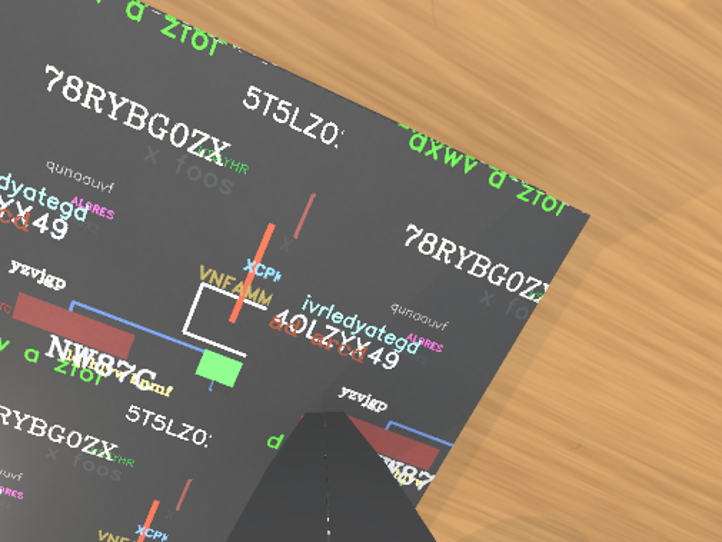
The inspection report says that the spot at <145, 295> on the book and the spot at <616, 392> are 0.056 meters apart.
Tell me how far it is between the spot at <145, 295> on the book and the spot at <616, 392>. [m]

0.056 meters

